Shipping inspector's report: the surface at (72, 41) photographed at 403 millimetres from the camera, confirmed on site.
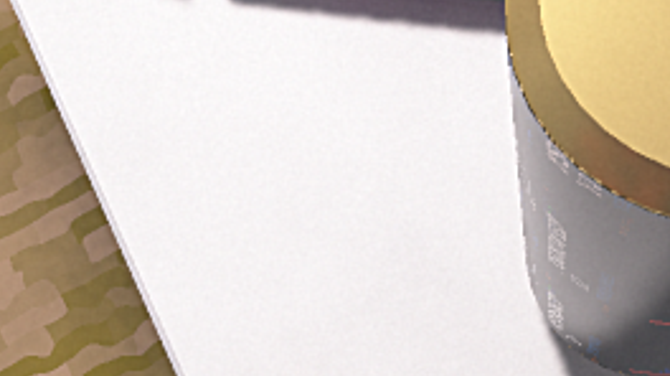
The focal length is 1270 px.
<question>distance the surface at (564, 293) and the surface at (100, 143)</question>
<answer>It comes to 167 millimetres.</answer>
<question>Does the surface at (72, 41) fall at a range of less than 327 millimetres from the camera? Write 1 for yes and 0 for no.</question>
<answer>0</answer>
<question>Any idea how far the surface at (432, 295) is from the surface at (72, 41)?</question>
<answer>I get 141 millimetres.</answer>
